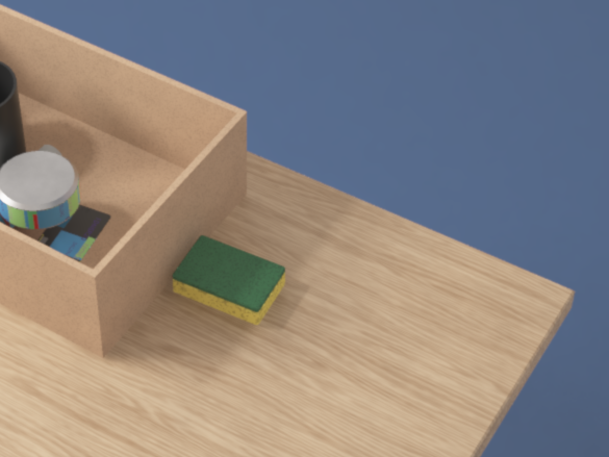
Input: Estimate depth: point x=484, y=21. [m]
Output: Approximately 3.08m.
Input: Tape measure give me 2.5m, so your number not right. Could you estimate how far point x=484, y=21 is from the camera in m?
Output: 2.5m from the camera.
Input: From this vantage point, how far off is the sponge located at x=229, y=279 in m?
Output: The camera is 1.28m from the sponge located at x=229, y=279.
